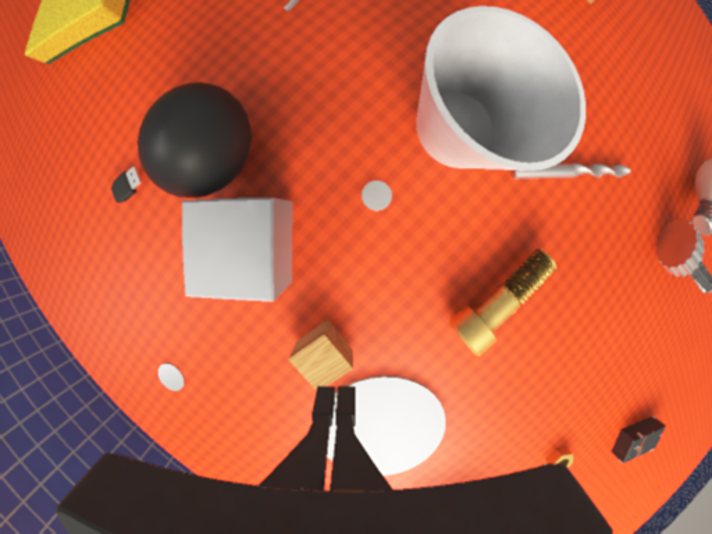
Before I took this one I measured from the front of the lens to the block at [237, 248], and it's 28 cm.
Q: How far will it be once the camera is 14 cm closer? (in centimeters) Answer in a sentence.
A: It works out to 14 cm.
